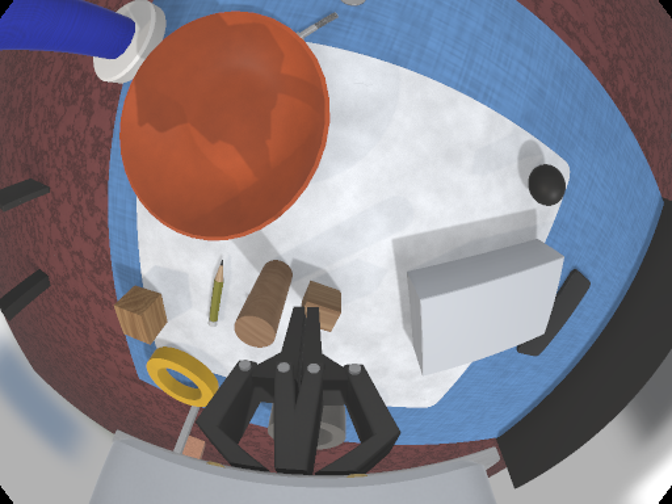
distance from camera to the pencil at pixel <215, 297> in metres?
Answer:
~0.236 m.
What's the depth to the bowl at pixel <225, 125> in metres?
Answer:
~0.175 m.
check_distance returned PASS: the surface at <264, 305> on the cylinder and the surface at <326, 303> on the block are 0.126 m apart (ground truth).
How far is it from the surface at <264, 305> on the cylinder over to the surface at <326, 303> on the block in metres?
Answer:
0.126 m.
